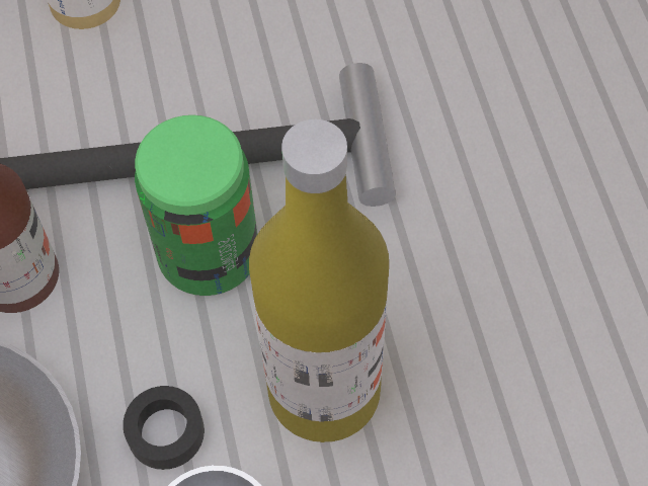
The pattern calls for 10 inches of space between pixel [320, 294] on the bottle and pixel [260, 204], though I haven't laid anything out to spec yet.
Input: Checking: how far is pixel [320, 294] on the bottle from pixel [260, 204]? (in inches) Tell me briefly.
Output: The Euclidean distance from pixel [320, 294] on the bottle to pixel [260, 204] measures 10.8 inches.
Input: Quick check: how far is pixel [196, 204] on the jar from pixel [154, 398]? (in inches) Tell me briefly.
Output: Going straight from pixel [196, 204] on the jar to pixel [154, 398] covers 5.6 inches.
